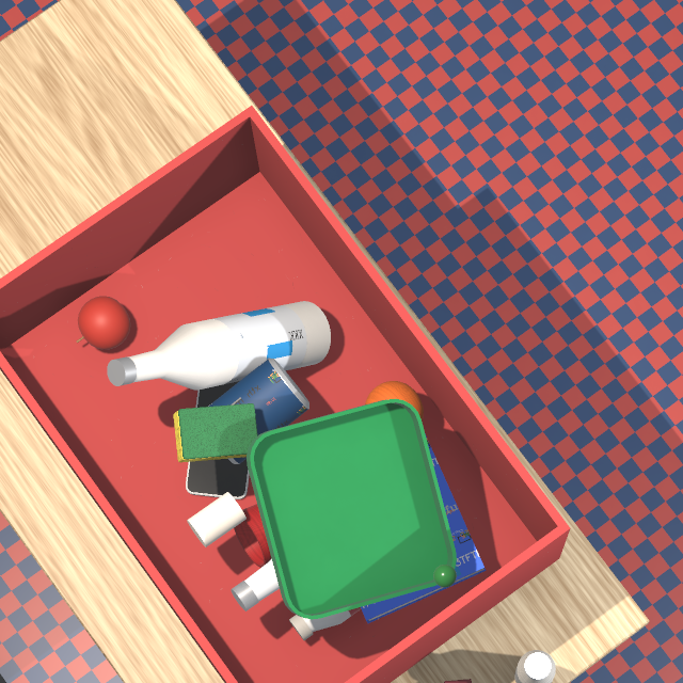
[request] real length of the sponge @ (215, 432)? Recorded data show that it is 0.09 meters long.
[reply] 0.09 meters
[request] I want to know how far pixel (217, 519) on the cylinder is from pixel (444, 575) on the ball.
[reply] 0.26 meters
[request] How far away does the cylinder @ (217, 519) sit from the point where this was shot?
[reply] 3.01 meters
